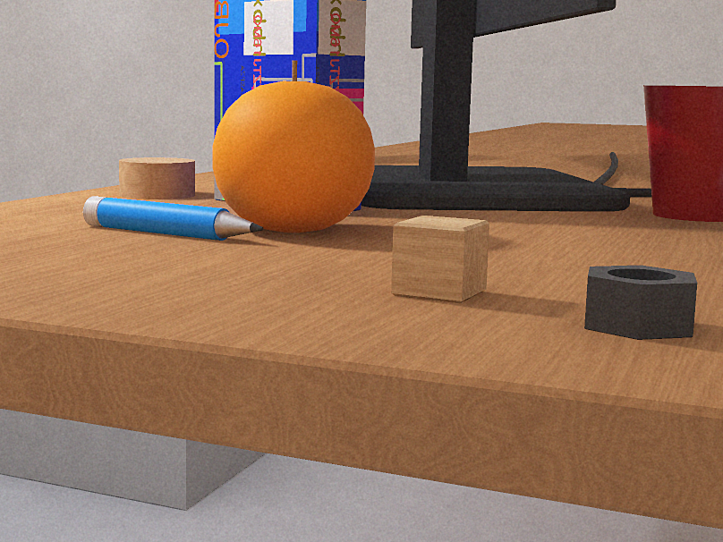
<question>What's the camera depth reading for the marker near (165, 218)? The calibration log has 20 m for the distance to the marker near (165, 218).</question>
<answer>20 m can't be right. It looks like about 20.2 in.</answer>
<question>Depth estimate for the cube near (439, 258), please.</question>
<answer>14.8 in</answer>
